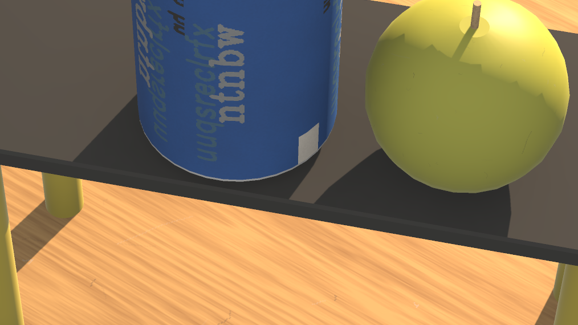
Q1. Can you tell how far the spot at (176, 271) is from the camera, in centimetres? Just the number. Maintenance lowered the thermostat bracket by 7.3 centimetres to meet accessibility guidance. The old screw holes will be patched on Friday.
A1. 79.2

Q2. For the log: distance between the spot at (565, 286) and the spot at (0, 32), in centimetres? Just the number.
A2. 21.1

